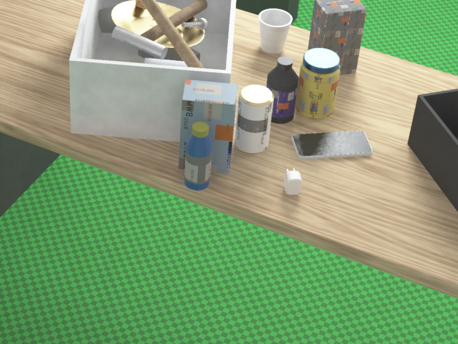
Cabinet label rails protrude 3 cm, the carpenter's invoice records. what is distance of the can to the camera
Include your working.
Real size ≈ 13.3 cm
Opposite edges: (250, 153), (257, 85)
Size in the image = √((257 − 250)² + (153 − 85)²) = 68 px
Focal length ≈ 1140 px
Depth = focal length × real size / size in the image = 1140 × 13.3 / 68 = 223.0 cm
